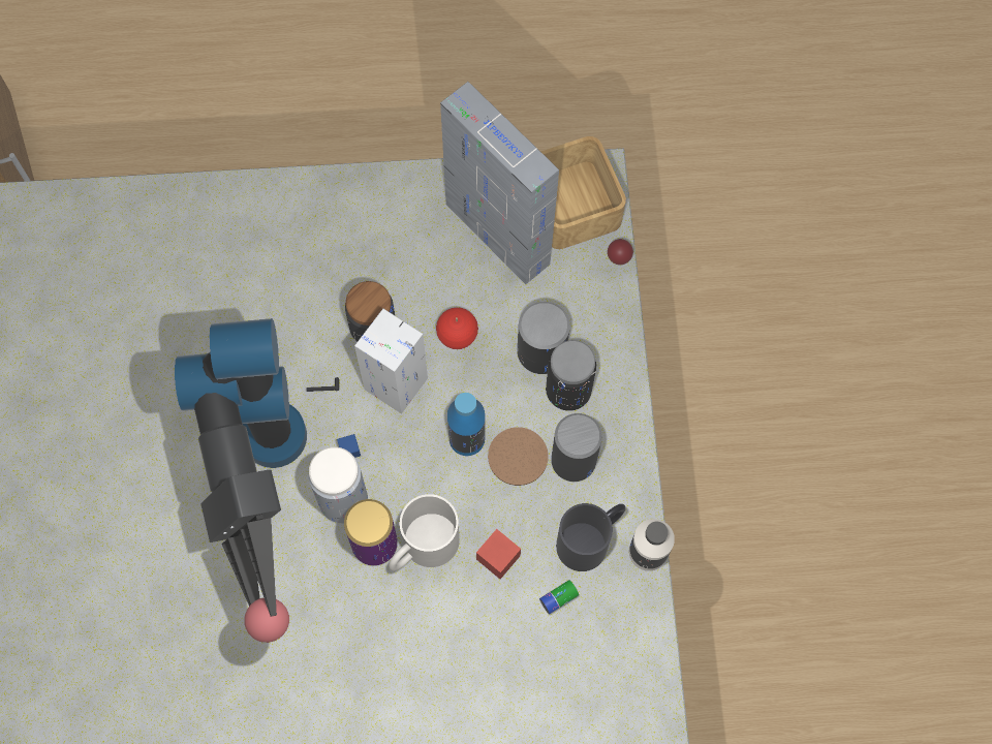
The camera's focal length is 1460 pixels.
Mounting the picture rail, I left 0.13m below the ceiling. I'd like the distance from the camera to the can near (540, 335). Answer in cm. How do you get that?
Real span ~ 7.1 cm
Edge pixels: (517, 336), (567, 339)
Apparent span = sqrt((567 - 517)**2 + (339 - 336)**2) = 50 px
Distance = focal length * real span / apparent span = 1460 * 7.1 / 50 = 207.3 cm
